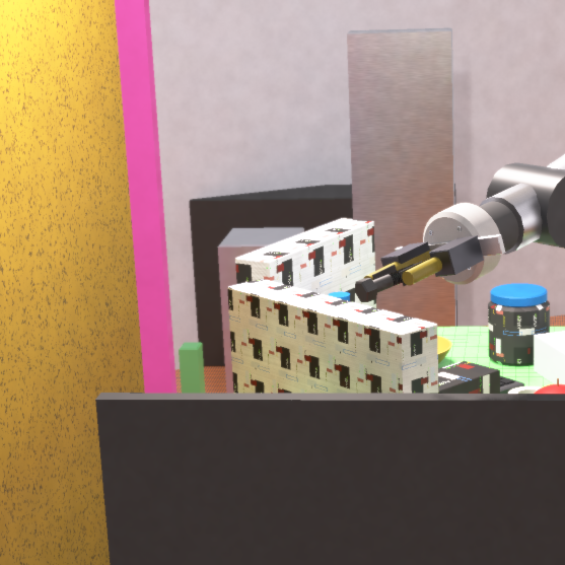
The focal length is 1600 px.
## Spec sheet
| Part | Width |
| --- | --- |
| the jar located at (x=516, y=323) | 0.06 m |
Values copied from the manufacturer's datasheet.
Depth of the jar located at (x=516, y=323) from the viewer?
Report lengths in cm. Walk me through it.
Actual size = 6.0 cm (your figure)
Endpoints: (488, 324), (549, 324)
Size in pixels = 549 - 488 = 61 px
Distance from the camera = focal length * actual size / size in pixels = 1600 * 6.0 / 61 = 157.4 cm
